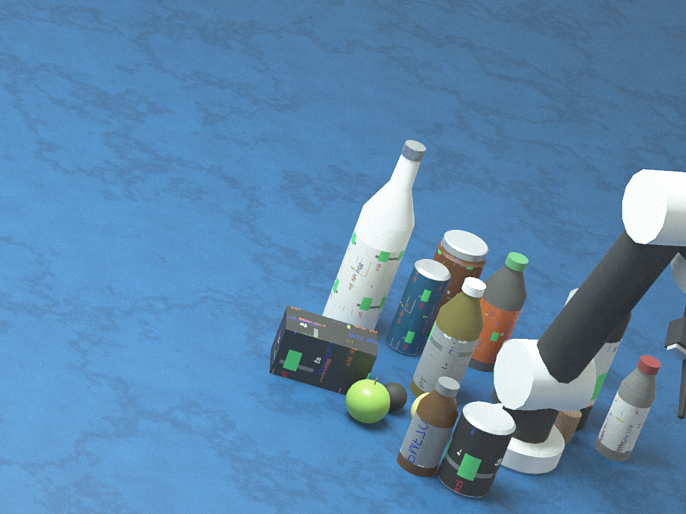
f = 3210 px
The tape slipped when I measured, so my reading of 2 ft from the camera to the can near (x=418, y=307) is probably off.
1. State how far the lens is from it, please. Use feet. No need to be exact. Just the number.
15
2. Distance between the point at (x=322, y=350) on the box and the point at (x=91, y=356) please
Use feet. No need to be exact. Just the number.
1
